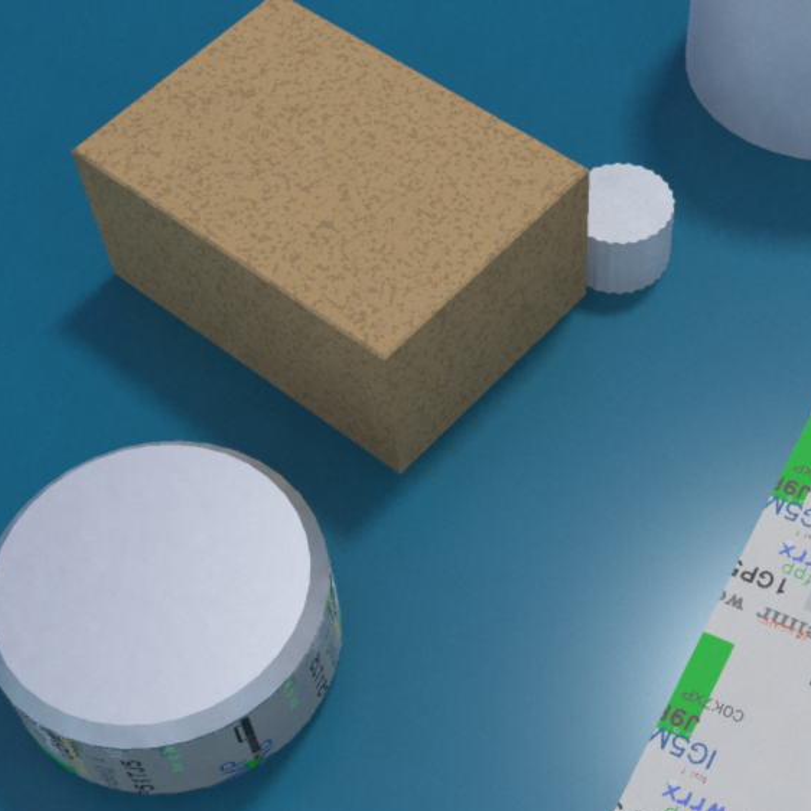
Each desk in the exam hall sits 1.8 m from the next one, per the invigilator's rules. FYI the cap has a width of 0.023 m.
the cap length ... 0.035 m
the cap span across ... 0.023 m
